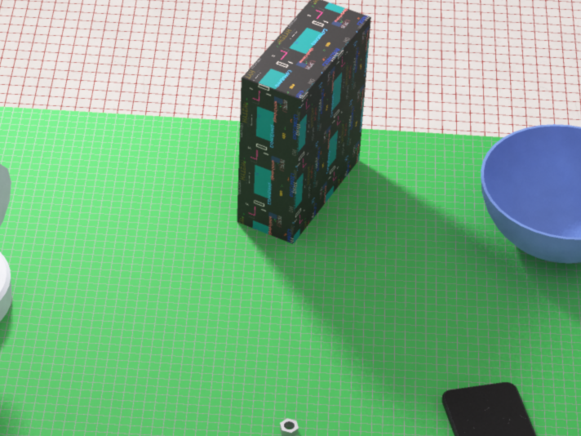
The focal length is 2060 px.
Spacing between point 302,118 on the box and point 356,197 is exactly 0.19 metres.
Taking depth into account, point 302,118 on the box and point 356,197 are 0.19 metres apart.
